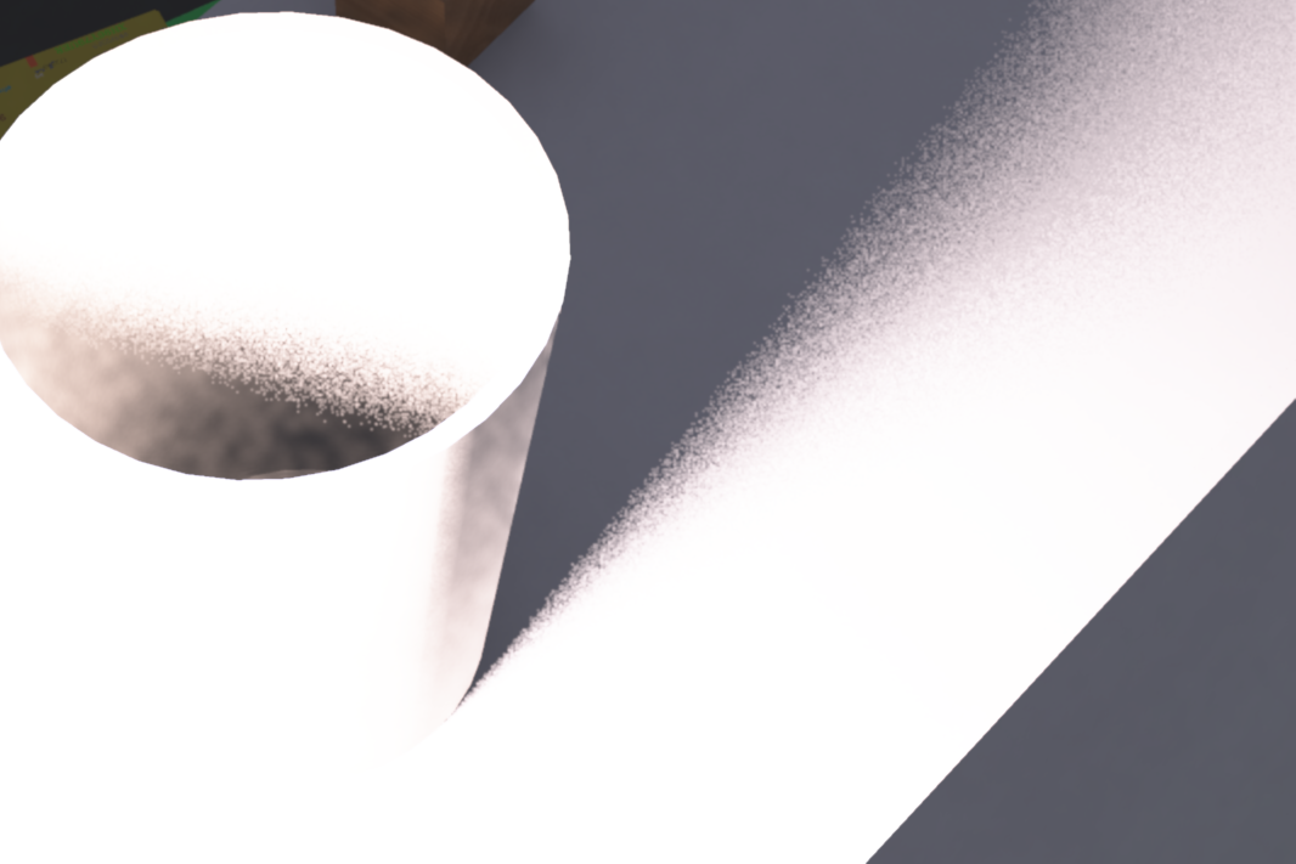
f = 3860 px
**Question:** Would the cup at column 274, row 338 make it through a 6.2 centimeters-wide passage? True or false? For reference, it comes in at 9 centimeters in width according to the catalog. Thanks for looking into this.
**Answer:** false

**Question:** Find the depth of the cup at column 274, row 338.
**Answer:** about 67.2 centimeters

